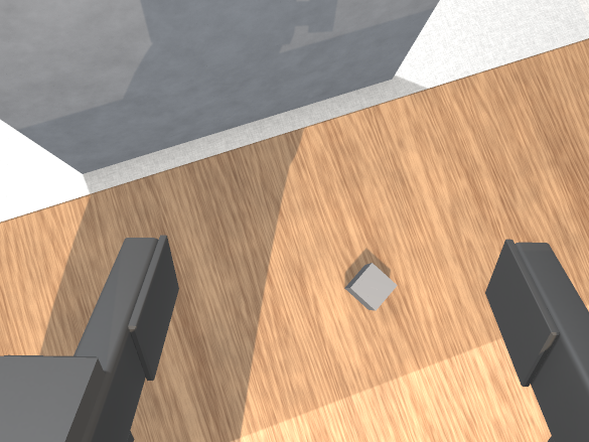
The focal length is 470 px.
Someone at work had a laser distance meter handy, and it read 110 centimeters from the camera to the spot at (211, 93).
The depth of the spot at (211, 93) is 110 centimeters.
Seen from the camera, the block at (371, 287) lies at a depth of 41.6 centimeters.
